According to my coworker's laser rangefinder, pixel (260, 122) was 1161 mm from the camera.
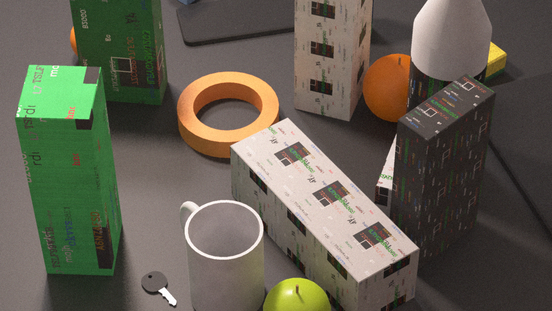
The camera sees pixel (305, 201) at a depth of 1040 mm.
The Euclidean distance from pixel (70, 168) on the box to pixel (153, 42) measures 210 mm.
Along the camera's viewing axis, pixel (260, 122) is 1161 mm out.
